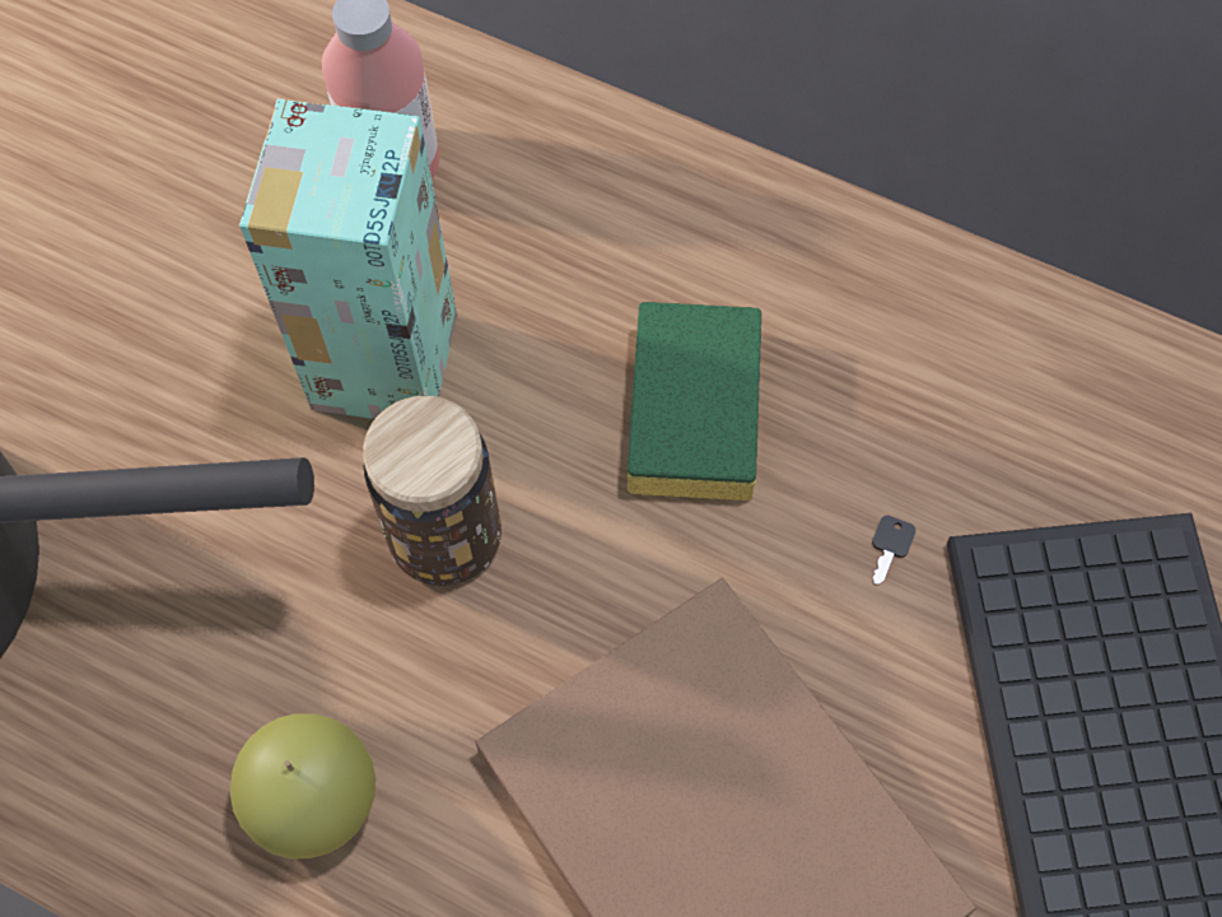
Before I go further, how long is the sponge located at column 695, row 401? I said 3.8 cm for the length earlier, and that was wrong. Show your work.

Distance: about 90.4 cm
Edges: (690, 495), (701, 305)
Apparent span = sqrt((701 - 690)^2 + (495 - 305)^2) = 190 px
Focal length: about 1670 px
True span = distance * apparent span / focal length = 90.4 * 190 / 1670 = 10.3 cm
